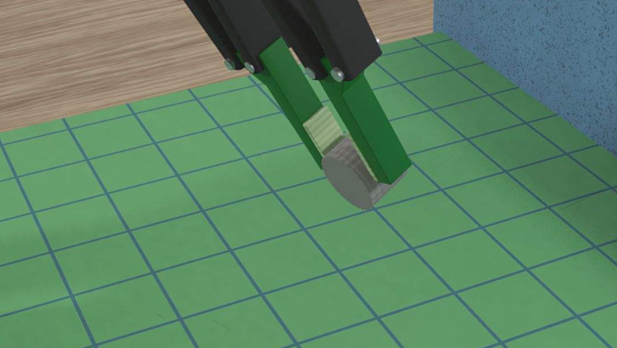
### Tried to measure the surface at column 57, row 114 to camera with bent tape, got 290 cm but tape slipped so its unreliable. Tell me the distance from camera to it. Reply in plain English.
The distance from the camera to the surface at column 57, row 114 is 252.6 cm.

